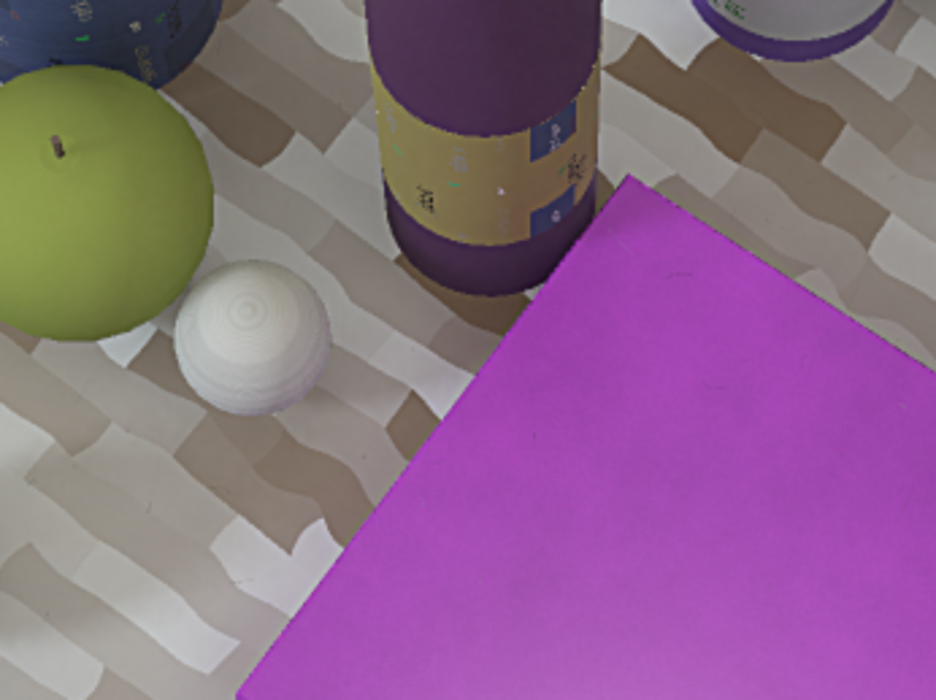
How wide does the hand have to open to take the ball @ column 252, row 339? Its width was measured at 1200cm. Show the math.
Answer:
1200cm can't be right, so I'll go by the picture.
Distance from the camera: about 102.6 cm
Opposite edges: (177, 337), (328, 337)
Apparent span = 328 - 177 = 151 px
Focal length: about 3790 px
Real span = distance from the camera * apparent span / focal length = 102.6 * 151 / 3790 = 4.1 cm
